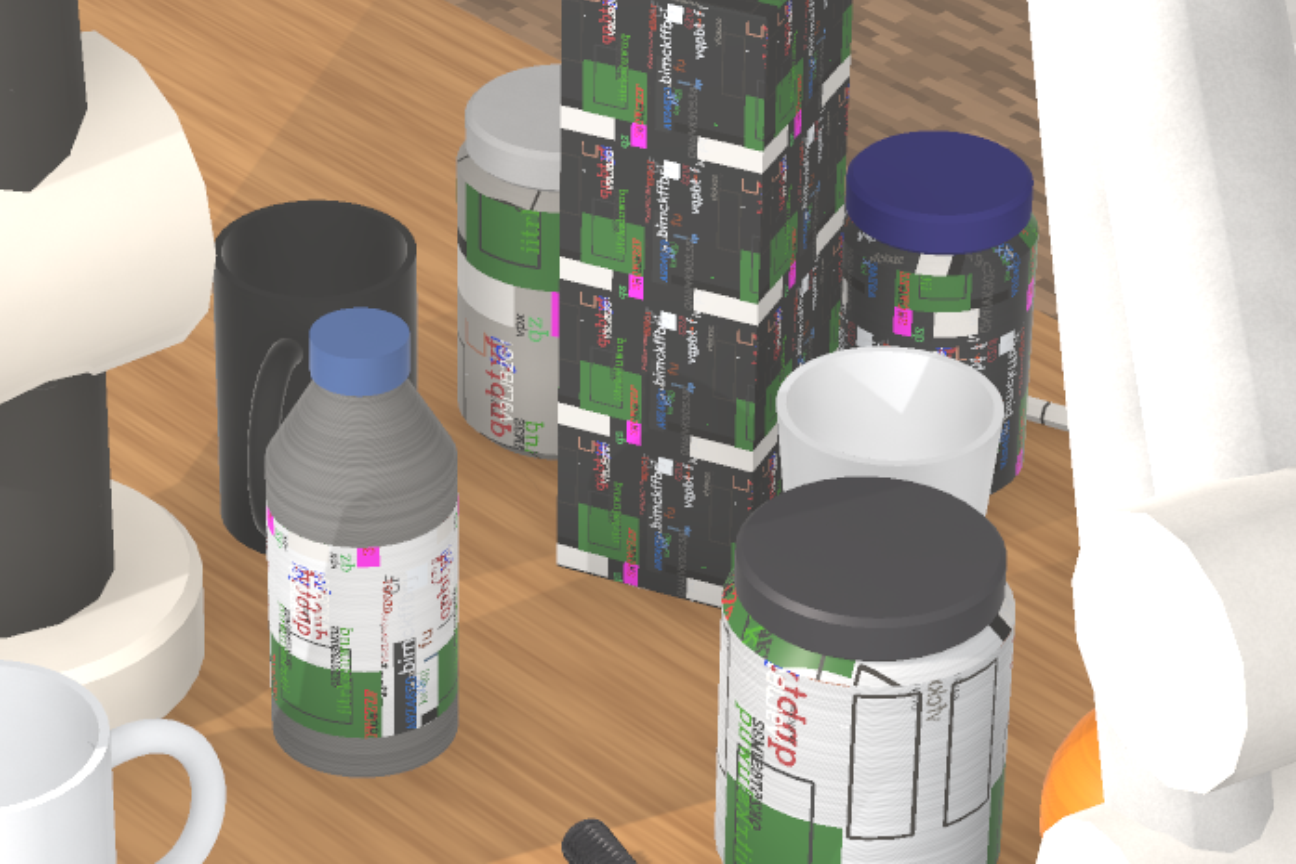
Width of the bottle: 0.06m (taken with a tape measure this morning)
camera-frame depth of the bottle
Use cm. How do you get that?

Physical span = 6.0 cm (from the question)
Edge pixels: (268, 544), (455, 541)
Apparent span = sqrt((455 - 268)^2 + (544 - 541)^2) = 187 px
Focal length ≈ 4960 px
Depth = focal length * physical span / apparent span = 4960 * 6.0 / 187 = 159.1 cm
